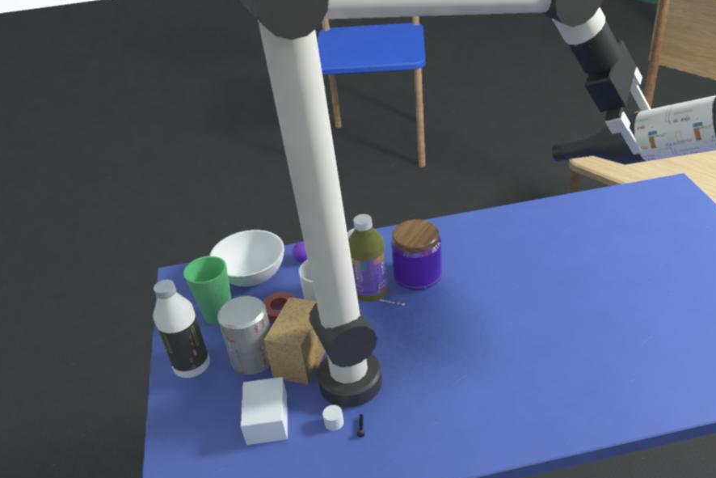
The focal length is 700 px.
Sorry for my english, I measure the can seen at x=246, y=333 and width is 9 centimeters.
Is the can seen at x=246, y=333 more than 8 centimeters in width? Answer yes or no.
Yes
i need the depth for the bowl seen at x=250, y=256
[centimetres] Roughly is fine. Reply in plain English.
That's 168 centimeters.
